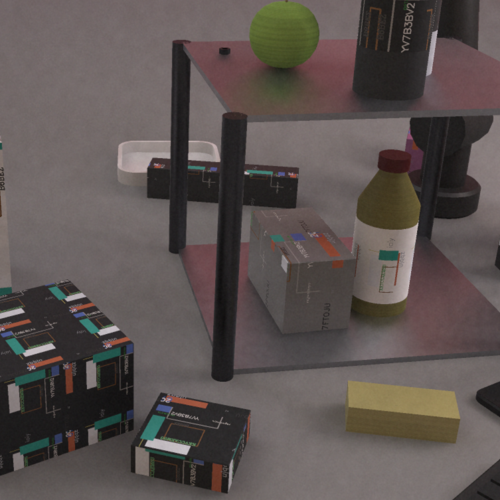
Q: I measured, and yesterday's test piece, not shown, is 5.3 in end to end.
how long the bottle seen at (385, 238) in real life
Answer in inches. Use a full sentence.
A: The longest visible dimension of the bottle seen at (385, 238) is 6.5 in.
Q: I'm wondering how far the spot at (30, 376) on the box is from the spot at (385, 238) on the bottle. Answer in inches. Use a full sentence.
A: The straight-line distance between the spot at (385, 238) on the bottle and the spot at (30, 376) on the box is 14.8 in.
